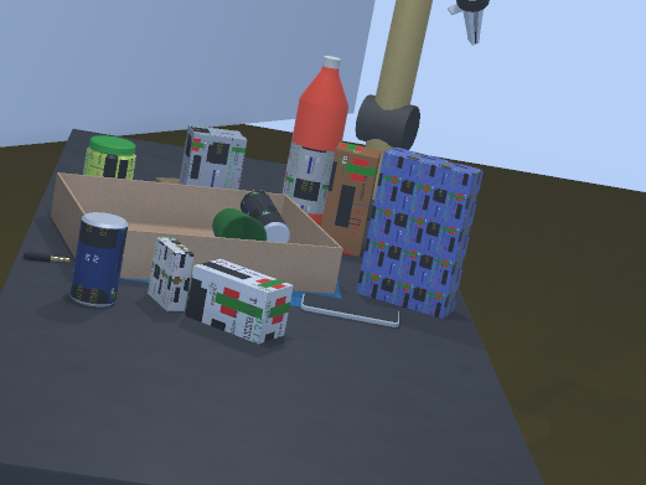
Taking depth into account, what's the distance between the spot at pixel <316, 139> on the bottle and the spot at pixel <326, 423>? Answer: 0.9 meters
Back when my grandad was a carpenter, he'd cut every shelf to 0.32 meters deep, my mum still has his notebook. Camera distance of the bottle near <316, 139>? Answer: 2.9 meters
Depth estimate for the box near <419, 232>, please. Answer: 2.6 meters
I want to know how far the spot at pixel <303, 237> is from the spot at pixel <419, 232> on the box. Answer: 0.26 meters
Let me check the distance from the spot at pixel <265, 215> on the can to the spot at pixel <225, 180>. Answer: 0.17 meters
